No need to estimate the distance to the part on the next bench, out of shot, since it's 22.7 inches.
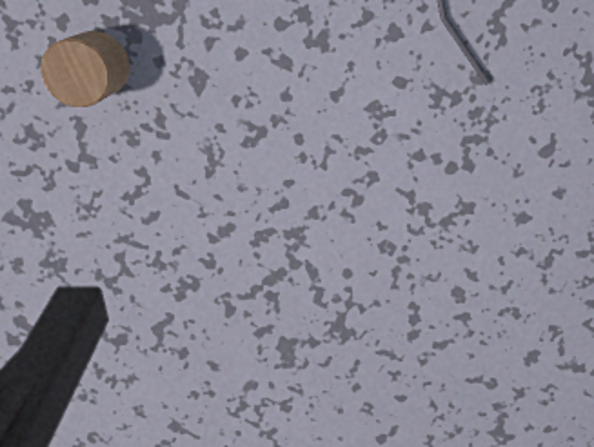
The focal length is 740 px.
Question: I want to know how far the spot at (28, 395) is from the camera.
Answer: approximately 3.9 inches

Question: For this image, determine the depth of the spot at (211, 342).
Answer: approximately 14.6 inches

